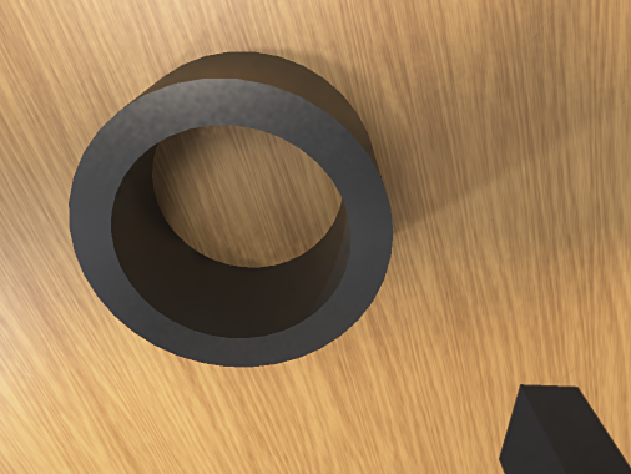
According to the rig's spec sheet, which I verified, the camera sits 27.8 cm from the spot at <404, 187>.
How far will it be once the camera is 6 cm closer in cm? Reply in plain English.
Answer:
That would be 21.8 cm.
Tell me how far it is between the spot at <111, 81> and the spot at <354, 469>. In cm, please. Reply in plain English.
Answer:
It comes to 29.4 cm.
